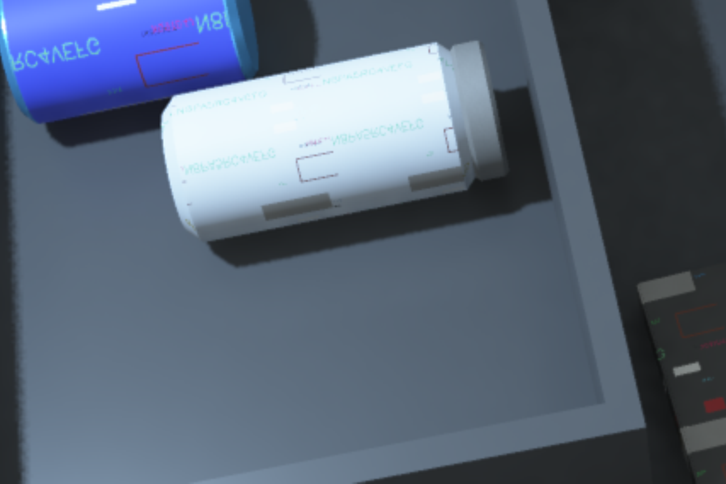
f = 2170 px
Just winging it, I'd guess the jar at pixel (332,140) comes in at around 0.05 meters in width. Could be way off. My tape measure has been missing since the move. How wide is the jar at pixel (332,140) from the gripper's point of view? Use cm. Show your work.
Distance from the camera ≈ 95.2 cm
Opposite edges: (317, 66), (346, 213)
Apparent size = sqrt((346 - 317)^2 + (213 - 66)^2) = 150 px
True size = distance from the camera * apparent size / focal length = 95.2 * 150 / 2170 = 6.6 cm
